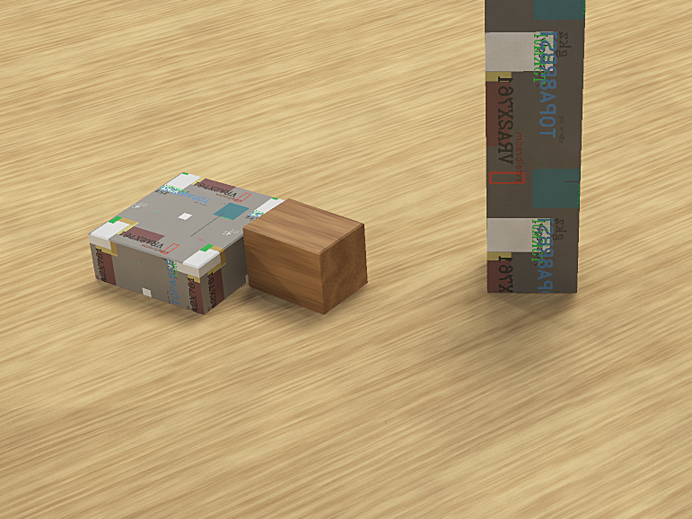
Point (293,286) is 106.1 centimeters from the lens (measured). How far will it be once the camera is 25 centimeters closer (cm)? 81.1
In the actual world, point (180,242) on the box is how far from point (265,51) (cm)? 44.9
